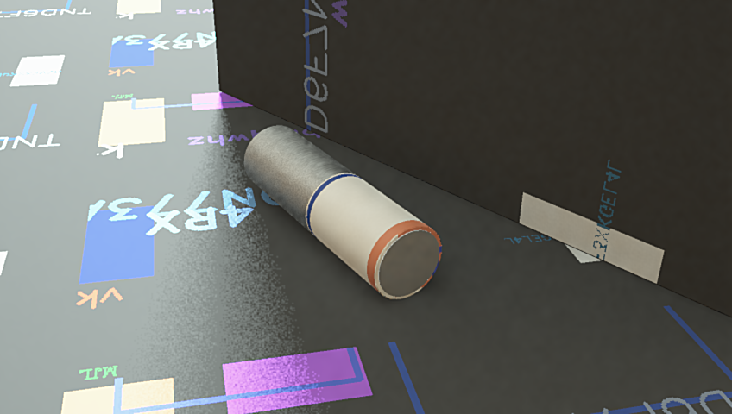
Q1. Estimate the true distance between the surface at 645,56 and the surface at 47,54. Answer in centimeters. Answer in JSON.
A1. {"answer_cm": 24.5}

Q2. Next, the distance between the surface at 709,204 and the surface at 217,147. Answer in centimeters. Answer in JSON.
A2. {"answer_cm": 14.5}

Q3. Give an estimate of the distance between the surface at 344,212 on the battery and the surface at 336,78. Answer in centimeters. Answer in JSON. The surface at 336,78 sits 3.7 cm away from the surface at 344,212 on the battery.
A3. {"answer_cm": 3.7}

